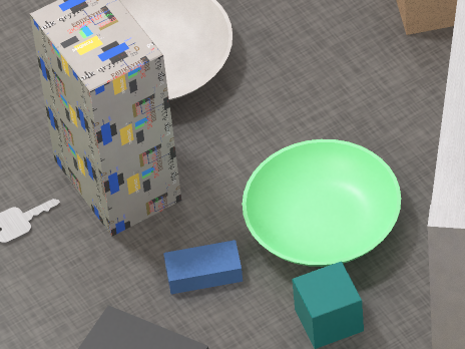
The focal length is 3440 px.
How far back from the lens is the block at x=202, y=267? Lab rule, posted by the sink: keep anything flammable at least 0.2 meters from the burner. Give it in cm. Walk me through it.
Physical size ≈ 5.5 cm
Opposite edges: (166, 273), (238, 260)
Apparent size = √((238 − 166)² + (273 − 260)²) = 73 px
Distance = focal length × physical size ÷ apparent size = 3440 × 5.5 ÷ 73 = 259.2 cm
